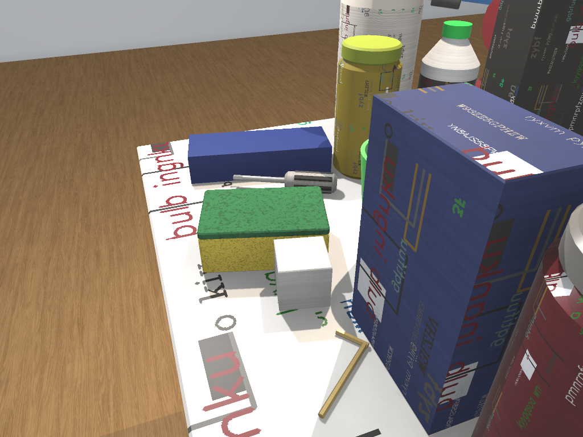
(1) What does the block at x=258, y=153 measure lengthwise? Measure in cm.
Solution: 14.8 cm
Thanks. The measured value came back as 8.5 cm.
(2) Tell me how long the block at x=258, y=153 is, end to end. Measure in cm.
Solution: 8.5 cm
